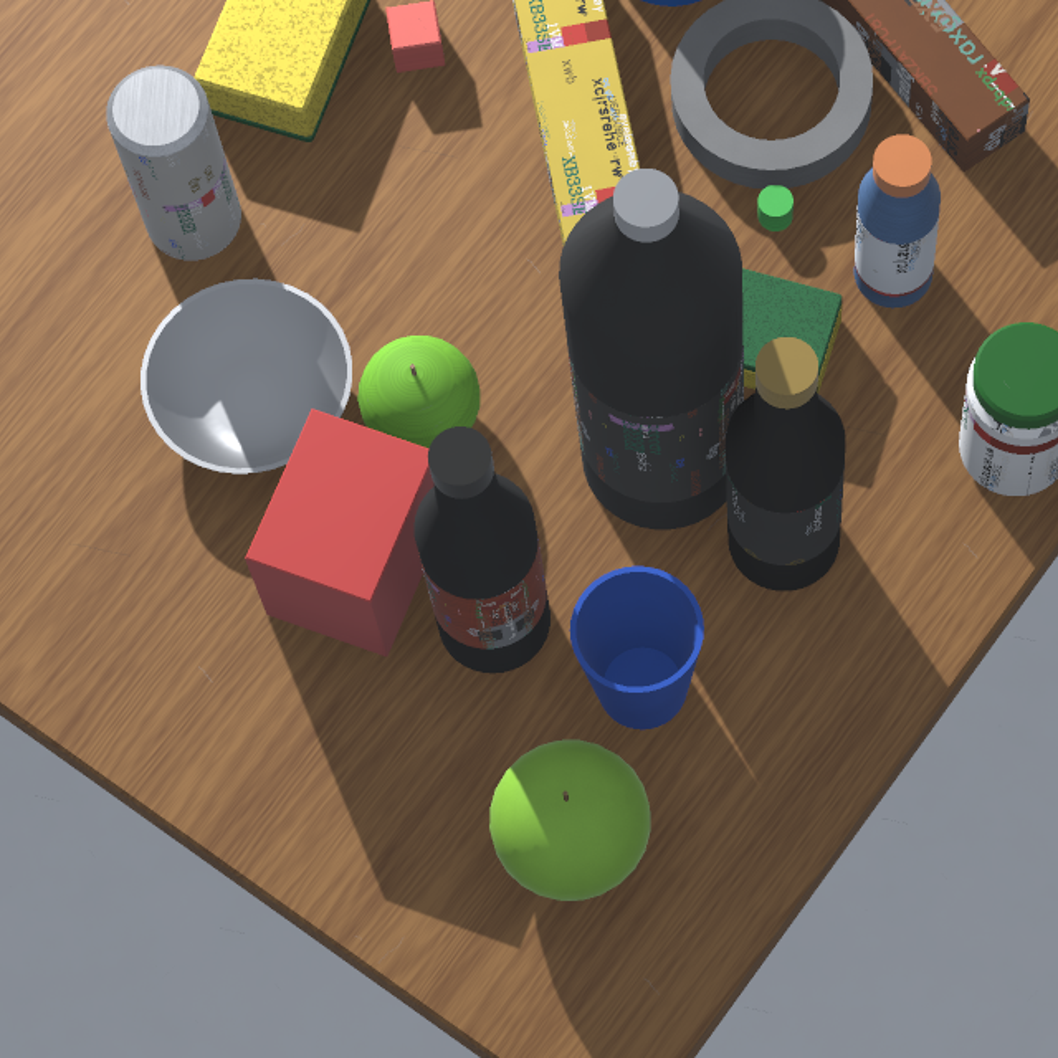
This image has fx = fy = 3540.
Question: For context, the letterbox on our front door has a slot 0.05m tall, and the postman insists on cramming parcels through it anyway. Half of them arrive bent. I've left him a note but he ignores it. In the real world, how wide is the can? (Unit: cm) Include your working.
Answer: Depth ≈ 186.4 cm
Edges: (127, 179), (221, 147)
Span in pixels = √((221 − 127)² + (179 − 147)²) = 99 px
Physical span = depth × span in pixels ÷ focal length = 186.4 × 99 ÷ 3540 = 5.2 cm
